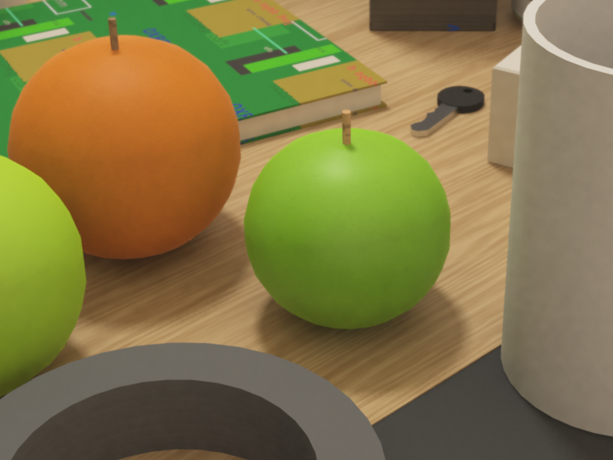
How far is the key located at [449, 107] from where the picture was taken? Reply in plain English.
Along the camera's viewing axis, the key located at [449, 107] is 52.4 cm out.
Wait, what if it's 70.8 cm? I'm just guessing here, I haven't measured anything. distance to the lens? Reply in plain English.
The key located at [449, 107] is at a depth of 52.4 cm.
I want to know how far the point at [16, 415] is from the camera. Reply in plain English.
The point at [16, 415] sits 33.2 cm from the camera.
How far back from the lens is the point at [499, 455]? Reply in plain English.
In camera coordinates, the point at [499, 455] has a depth of 35.2 cm.
